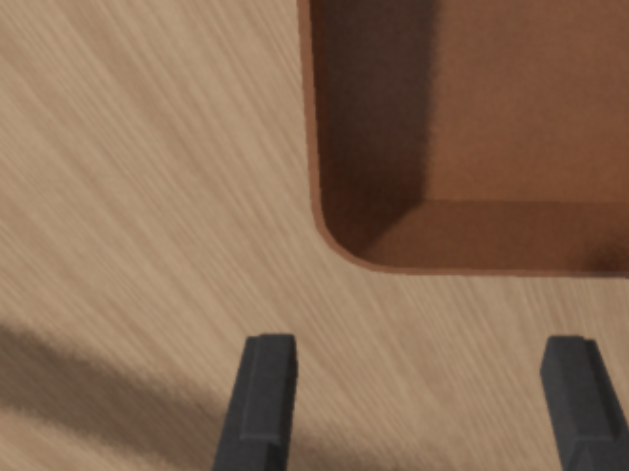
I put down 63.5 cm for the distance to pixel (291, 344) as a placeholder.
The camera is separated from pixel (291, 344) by 14 cm.
